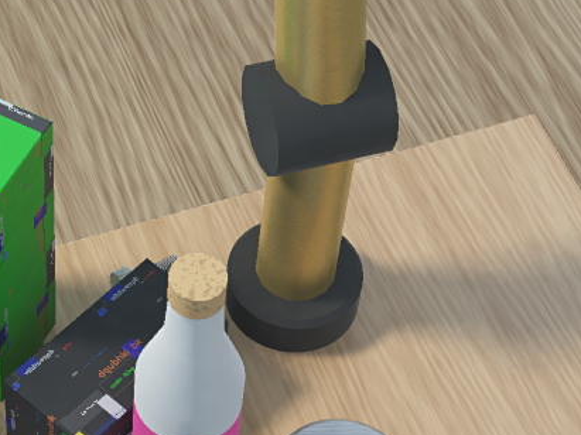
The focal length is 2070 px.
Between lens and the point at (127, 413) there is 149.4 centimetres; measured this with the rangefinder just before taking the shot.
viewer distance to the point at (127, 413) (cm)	149.4
